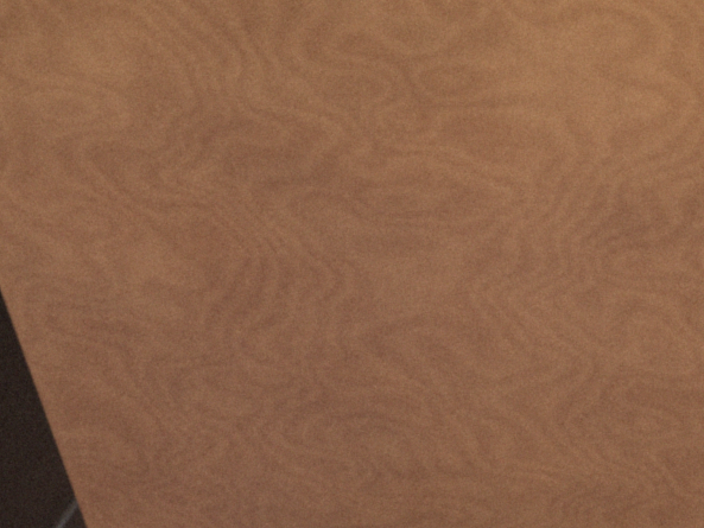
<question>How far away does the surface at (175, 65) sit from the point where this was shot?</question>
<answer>73.7 centimetres</answer>
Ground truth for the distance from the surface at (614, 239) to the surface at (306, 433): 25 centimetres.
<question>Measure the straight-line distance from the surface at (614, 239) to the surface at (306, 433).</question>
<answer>25 centimetres</answer>
